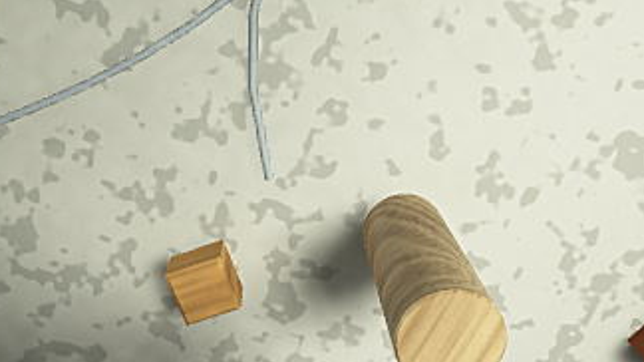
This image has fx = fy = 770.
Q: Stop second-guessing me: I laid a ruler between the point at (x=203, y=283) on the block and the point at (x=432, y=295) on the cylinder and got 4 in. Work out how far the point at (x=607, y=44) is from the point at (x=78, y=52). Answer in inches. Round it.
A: 7
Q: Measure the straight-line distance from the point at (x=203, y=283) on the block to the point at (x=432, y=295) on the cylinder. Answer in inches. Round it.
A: 4
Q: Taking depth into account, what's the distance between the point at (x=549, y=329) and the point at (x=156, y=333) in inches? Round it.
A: 6
